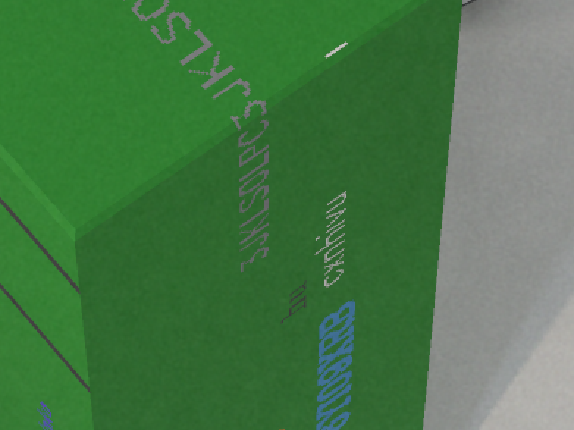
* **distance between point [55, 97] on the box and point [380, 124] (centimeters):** 5
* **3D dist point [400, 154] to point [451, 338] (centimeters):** 13
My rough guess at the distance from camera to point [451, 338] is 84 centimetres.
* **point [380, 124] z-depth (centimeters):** 42
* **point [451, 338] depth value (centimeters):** 56
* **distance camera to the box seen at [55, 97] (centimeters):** 39
